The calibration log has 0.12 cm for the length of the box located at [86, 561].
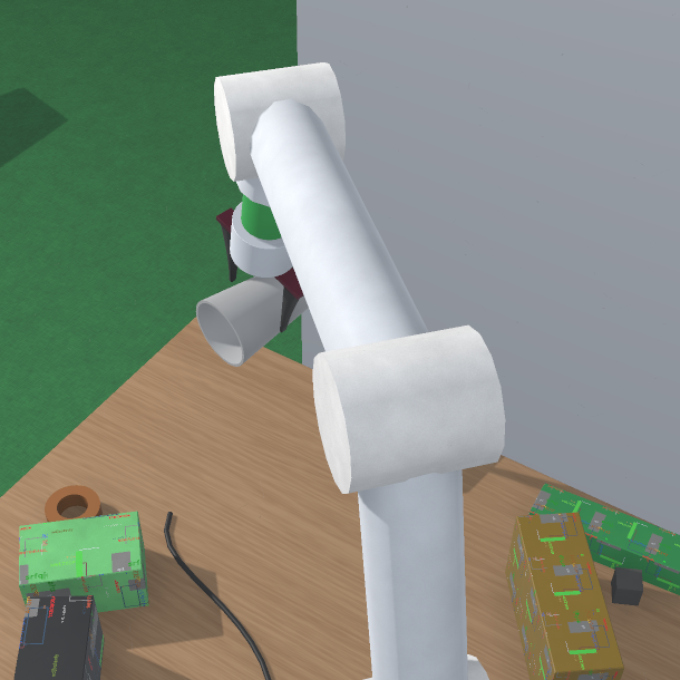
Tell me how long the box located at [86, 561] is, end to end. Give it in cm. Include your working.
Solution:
0.12 cm can't be right, so I'll go by the picture.
Distance ≈ 109.3 cm
Opposite edges: (19, 573), (143, 558)
Size in pixels = √((143 - 19)² + (573 - 558)²) = 125 px
Focal length ≈ 1160 px
Actual size = distance · size in pixels / focal length = 109.3 · 125 / 1160 = 11.8 cm
